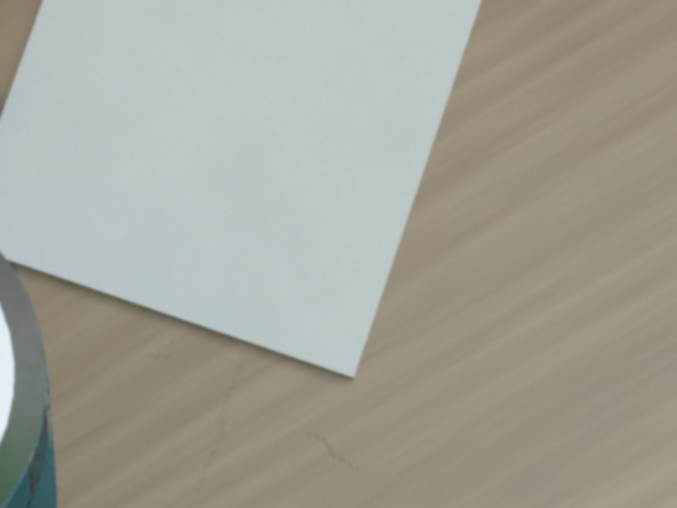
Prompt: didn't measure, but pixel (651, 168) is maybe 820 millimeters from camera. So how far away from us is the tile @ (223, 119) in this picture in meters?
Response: 0.6 m

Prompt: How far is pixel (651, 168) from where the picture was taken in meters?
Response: 0.607 m

